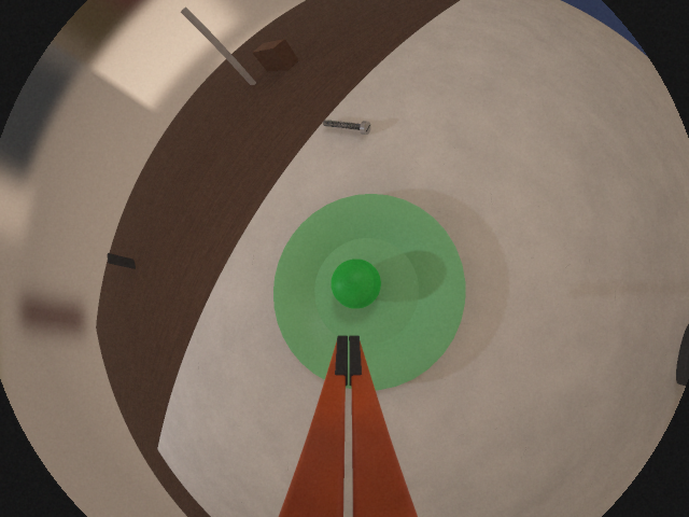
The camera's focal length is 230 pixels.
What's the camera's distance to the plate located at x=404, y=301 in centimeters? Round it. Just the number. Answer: 17
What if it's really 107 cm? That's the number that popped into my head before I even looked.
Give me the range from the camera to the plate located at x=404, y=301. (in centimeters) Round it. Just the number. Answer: 17
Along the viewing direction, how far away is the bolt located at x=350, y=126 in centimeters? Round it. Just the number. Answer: 21
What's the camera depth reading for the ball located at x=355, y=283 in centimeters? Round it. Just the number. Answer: 15
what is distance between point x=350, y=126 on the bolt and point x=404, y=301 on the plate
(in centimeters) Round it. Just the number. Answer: 18
